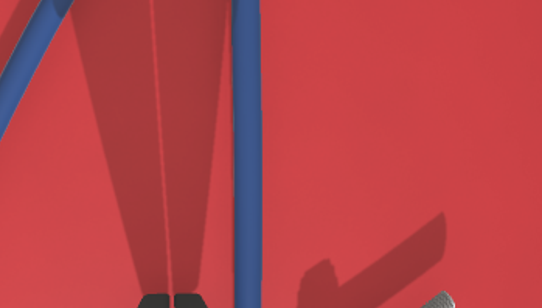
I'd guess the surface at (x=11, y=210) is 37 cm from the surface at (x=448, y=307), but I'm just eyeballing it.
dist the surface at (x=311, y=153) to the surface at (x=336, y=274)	3.1 cm
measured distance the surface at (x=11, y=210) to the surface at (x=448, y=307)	10.7 cm
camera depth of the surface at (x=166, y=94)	11.5 cm
